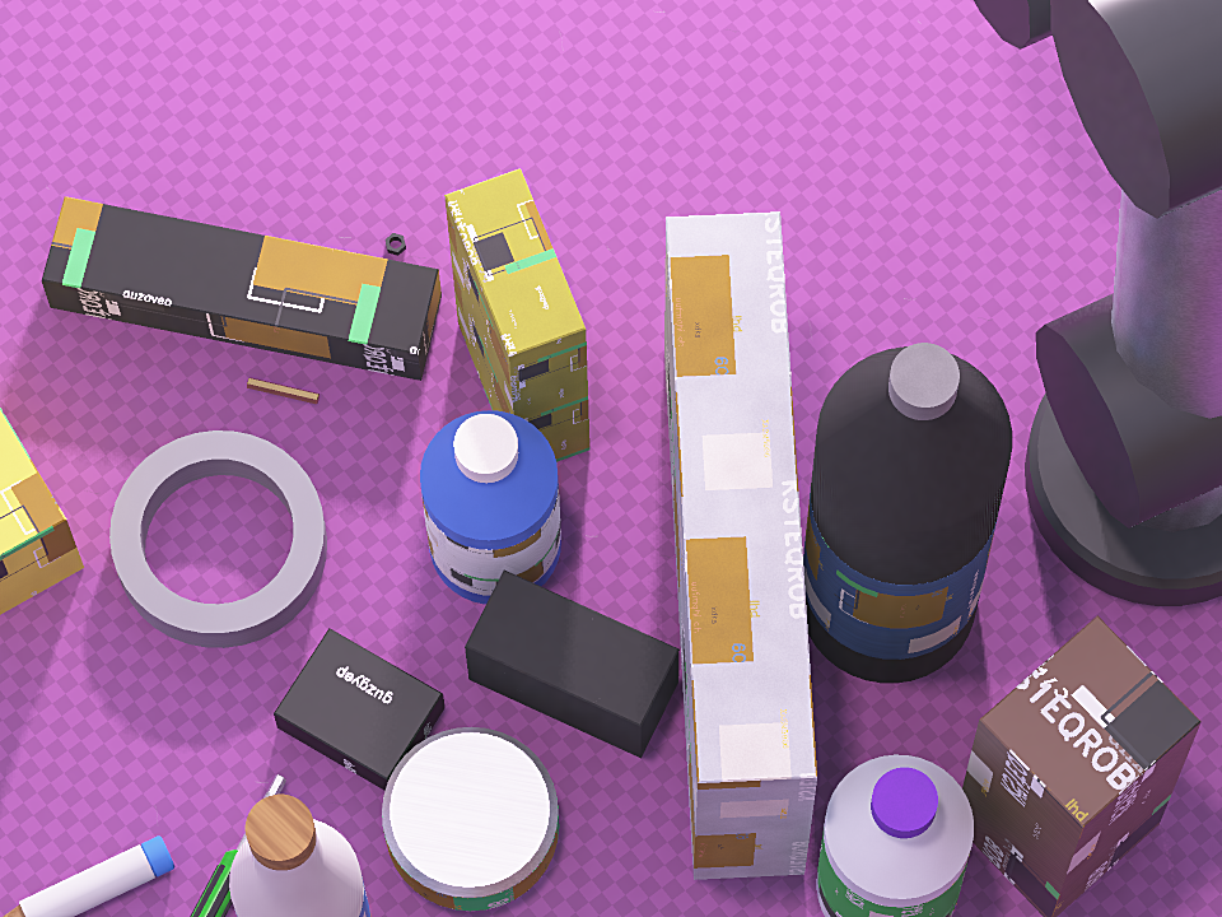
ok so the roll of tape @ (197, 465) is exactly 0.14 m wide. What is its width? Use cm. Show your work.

Actual size = 14.0 cm (from the question)
No estimate is needed, so the answer is 14.0 cm.
